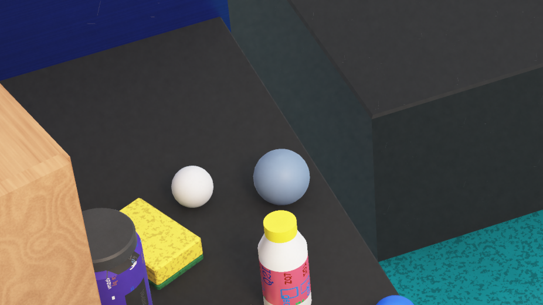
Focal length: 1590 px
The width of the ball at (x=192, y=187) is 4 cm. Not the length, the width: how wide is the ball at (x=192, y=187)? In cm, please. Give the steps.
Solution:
True size = 4.0 cm, as given
No estimate is needed, so the answer is 4.0 cm.
